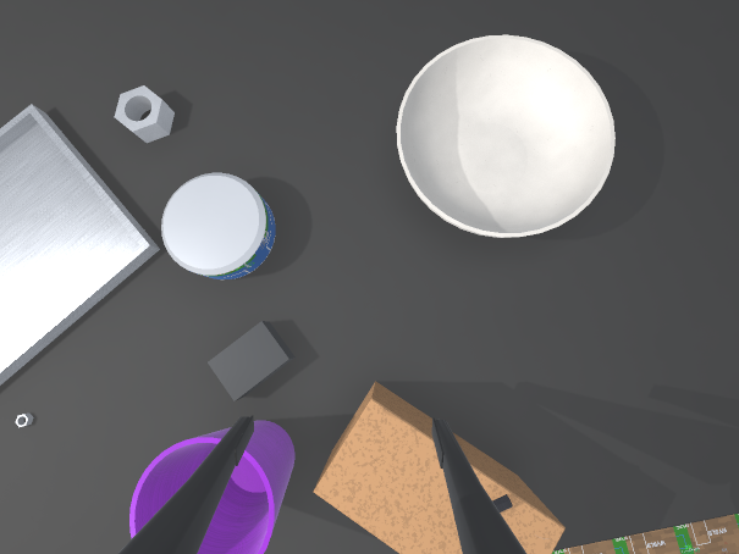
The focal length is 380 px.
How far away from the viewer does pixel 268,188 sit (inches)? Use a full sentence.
Measured from the camera, pixel 268,188 is 13.3 in away.
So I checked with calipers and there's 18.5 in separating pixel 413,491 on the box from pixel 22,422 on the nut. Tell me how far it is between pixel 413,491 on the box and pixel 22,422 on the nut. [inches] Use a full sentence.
The Euclidean distance from pixel 413,491 on the box to pixel 22,422 on the nut measures 18.5 in.
